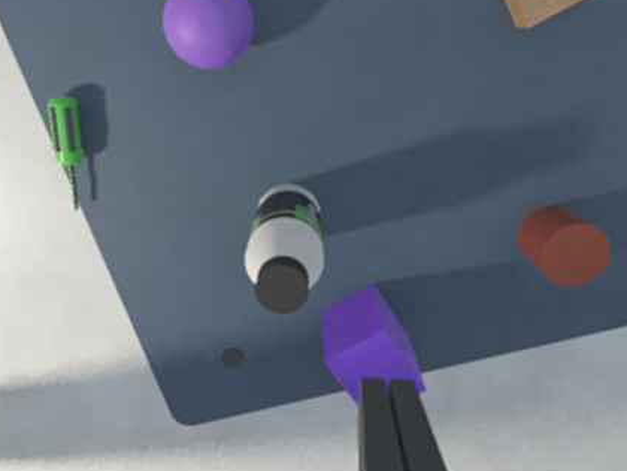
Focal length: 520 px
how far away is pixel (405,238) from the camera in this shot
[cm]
41 cm.
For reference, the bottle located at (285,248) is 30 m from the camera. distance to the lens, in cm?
It looks closer to 30.1 cm, so I'd double-check that 30 m.
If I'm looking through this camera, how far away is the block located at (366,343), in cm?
36.5 cm.
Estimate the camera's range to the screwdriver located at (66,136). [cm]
35.5 cm.
